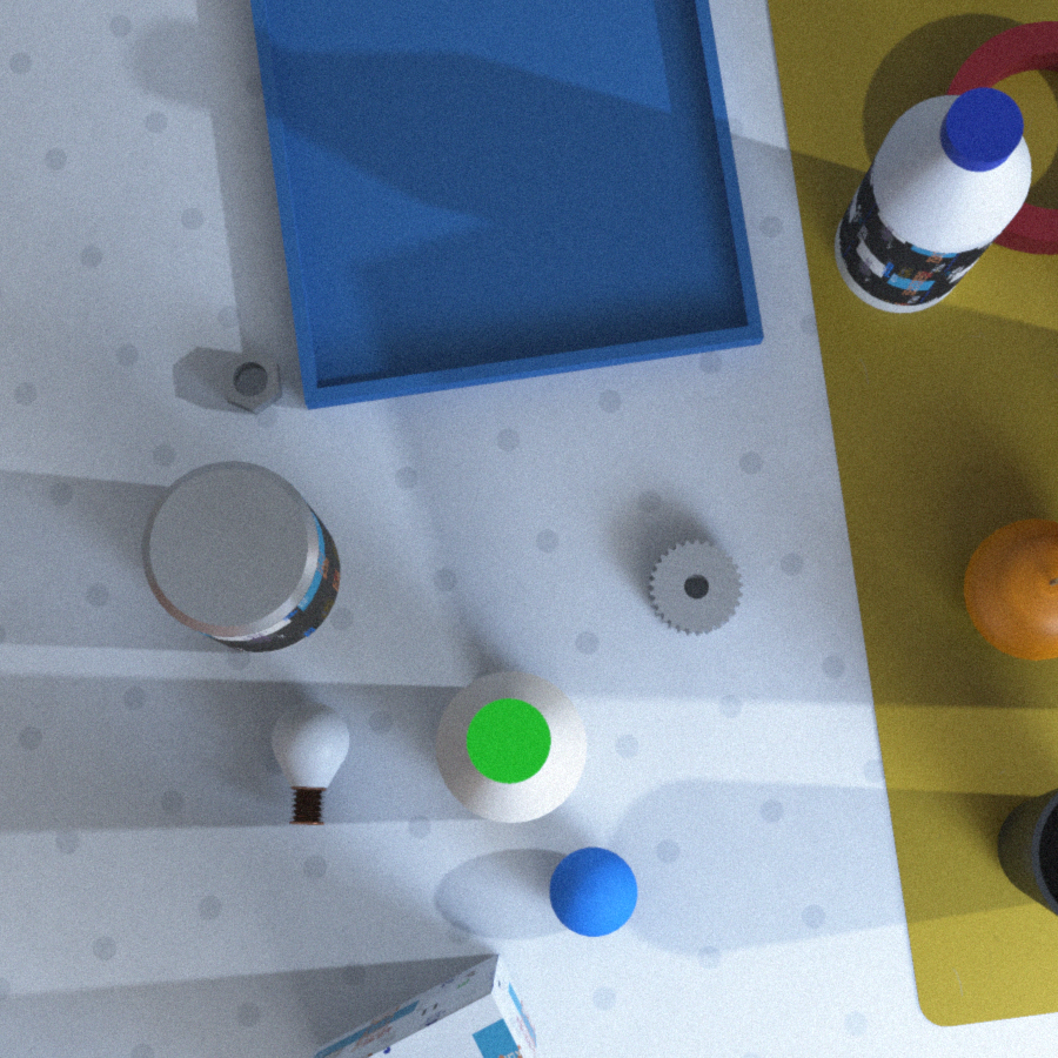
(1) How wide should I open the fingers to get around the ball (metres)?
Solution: Around 0.039 metres.
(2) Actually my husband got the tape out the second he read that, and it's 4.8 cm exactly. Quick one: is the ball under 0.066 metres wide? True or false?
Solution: True.
